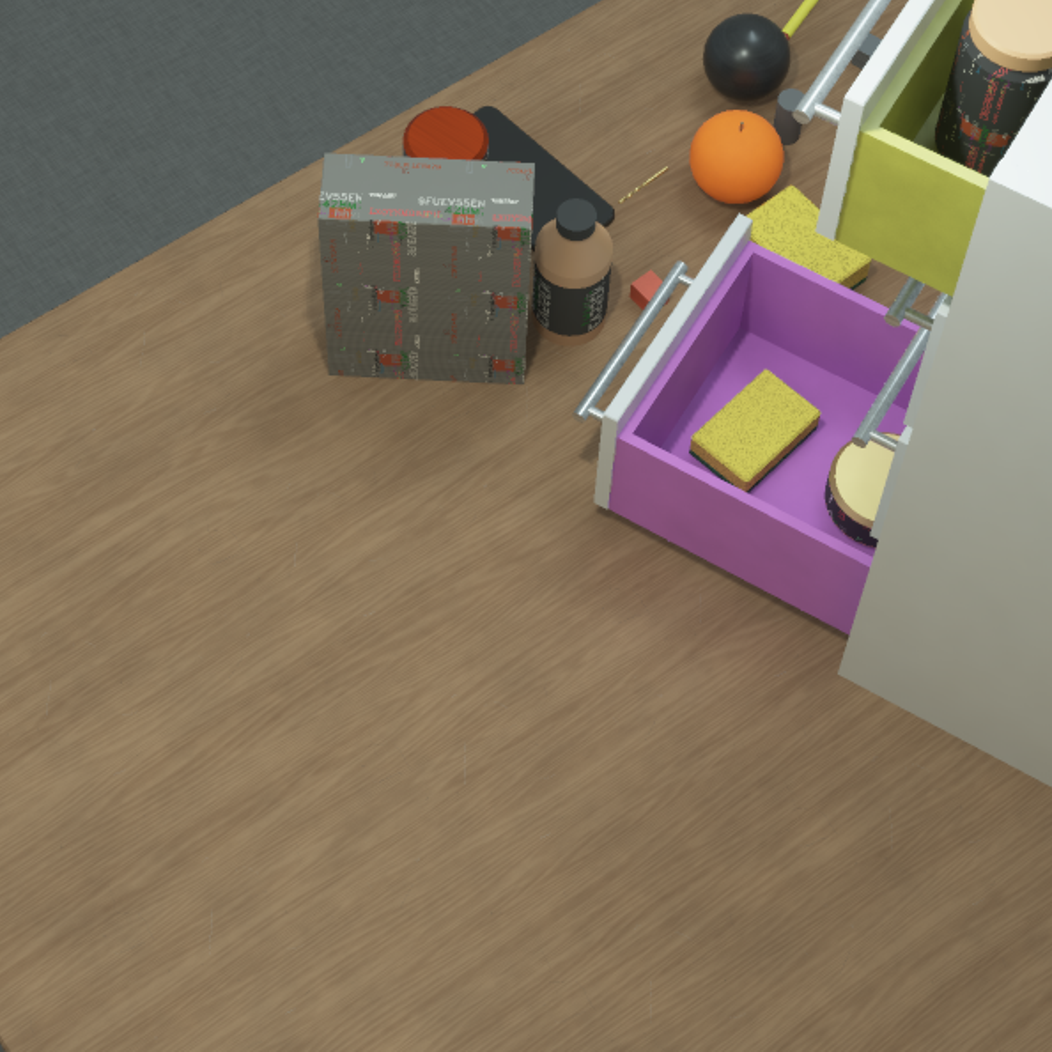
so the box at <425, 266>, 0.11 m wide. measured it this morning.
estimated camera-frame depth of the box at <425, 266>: 1.35 m
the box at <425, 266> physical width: 0.11 m
